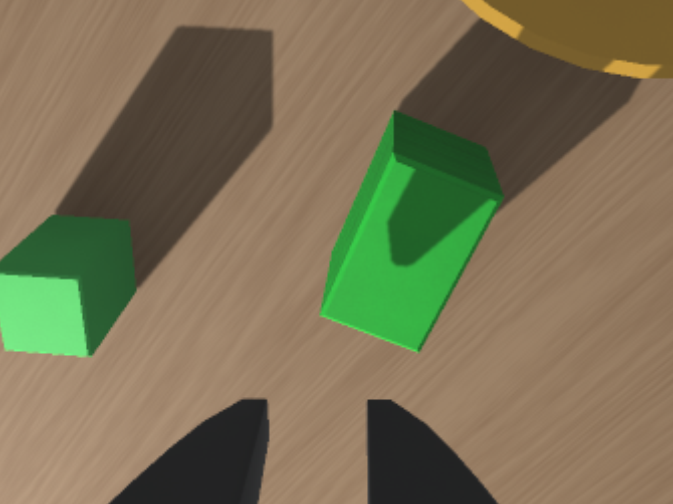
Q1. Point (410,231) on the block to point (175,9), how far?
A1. The Euclidean distance from point (410,231) on the block to point (175,9) measures 8.5 cm.

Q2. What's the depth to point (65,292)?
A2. Point (65,292) sits 17.7 cm from the camera.

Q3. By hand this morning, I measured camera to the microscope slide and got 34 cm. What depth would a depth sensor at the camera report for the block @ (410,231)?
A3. The distance from the camera to the block @ (410,231) is 16 cm.

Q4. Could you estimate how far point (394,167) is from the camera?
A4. In camera coordinates, point (394,167) has a depth of 15.3 cm.

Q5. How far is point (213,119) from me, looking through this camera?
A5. Relative to the camera, point (213,119) sits at a depth of 19.1 cm.

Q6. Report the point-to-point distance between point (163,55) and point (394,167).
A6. In the real scene, point (163,55) and point (394,167) are separated by 7.5 cm, point to point.

